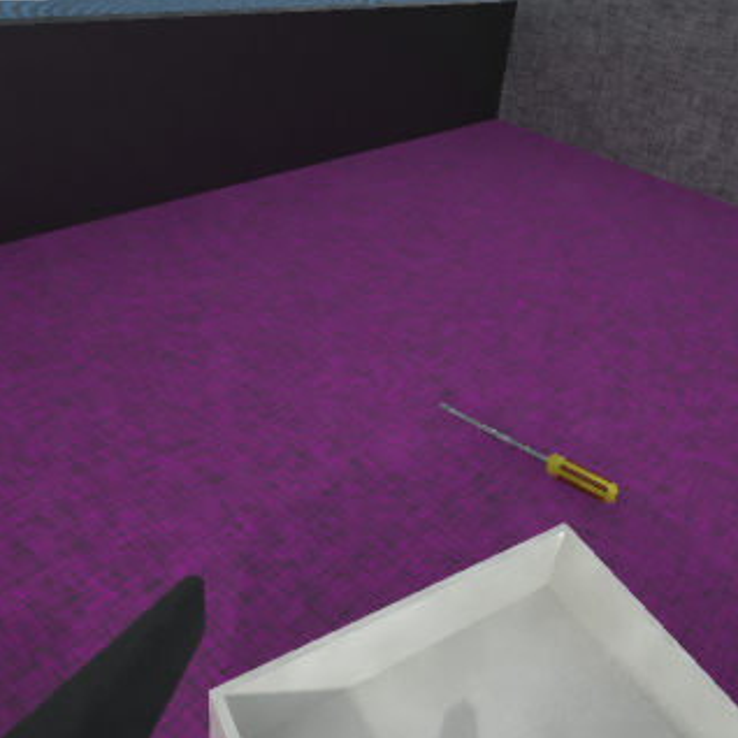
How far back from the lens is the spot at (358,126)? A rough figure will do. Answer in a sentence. The spot at (358,126) is at a depth of 0.88 m.
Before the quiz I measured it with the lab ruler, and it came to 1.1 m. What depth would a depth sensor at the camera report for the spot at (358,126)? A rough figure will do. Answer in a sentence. The depth of the spot at (358,126) is 1.1 m.
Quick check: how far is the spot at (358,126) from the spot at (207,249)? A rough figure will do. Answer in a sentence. Measured point to point, the spot at (358,126) and the spot at (207,249) are 0.39 m apart.
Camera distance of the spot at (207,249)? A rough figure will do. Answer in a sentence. The spot at (207,249) sits 0.84 m from the camera.
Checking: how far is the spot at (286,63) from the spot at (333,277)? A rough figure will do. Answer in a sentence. A string stretched from the spot at (286,63) to the spot at (333,277) would measure 0.34 m.
